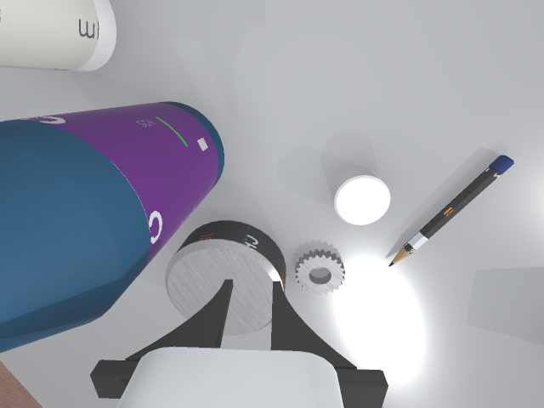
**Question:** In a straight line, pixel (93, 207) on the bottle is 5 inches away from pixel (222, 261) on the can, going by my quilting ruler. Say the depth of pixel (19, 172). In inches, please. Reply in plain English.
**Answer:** 2.8 inches from the camera.

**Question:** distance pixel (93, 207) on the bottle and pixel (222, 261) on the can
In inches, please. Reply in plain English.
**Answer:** It comes to 5 inches.

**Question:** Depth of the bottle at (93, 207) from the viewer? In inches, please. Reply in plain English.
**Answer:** The camera is 3.2 inches from the bottle at (93, 207).

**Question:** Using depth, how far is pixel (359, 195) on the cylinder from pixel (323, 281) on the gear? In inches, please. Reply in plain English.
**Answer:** I get 3.8 inches.

